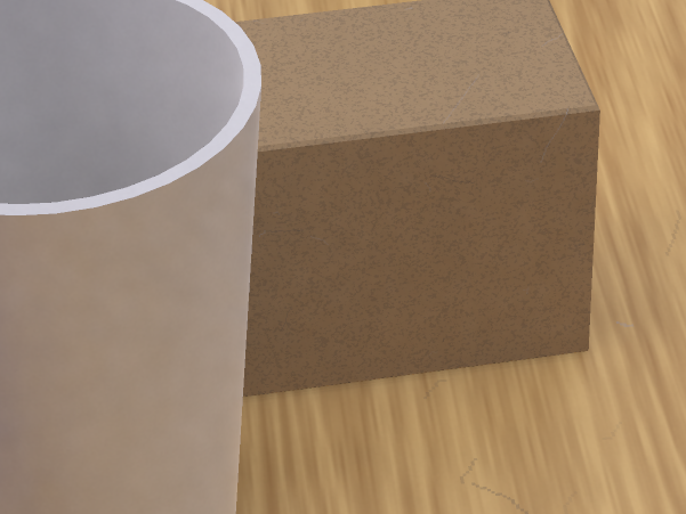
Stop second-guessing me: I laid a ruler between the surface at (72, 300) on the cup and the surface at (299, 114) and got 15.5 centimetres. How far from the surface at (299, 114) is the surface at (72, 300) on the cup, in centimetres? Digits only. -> 15.5
